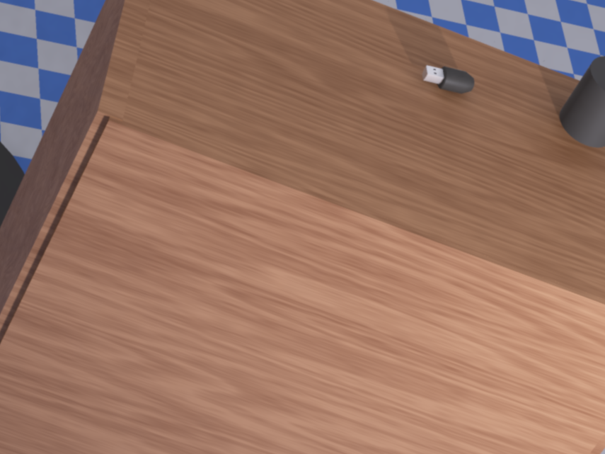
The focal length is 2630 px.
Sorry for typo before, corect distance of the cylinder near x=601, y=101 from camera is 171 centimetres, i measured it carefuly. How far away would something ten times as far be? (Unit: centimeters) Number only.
1710
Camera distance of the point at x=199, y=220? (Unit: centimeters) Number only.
162
